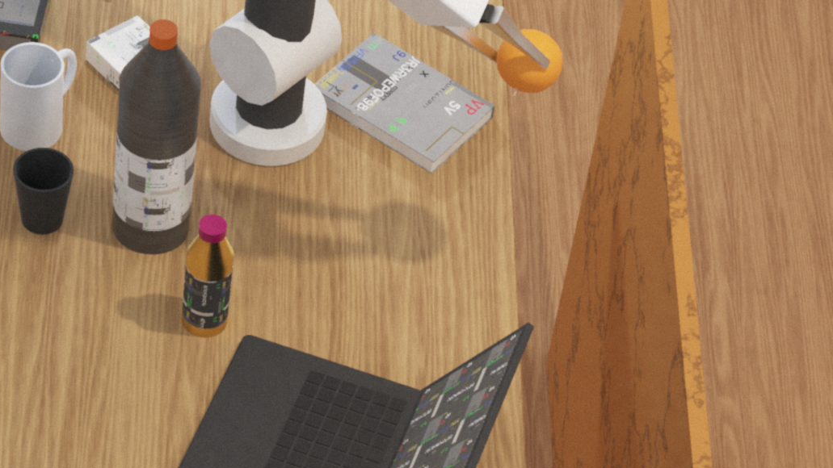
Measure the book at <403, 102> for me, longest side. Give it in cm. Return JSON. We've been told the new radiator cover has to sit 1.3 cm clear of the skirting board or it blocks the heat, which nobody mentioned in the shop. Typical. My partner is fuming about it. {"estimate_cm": 18}
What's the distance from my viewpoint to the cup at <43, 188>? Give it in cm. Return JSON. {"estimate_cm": 359}
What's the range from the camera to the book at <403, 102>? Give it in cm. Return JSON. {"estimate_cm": 373}
